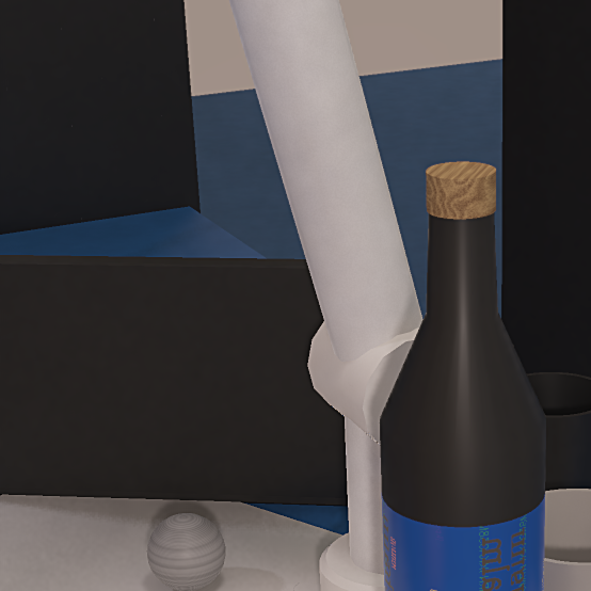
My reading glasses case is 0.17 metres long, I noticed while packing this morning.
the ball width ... 0.046 metres
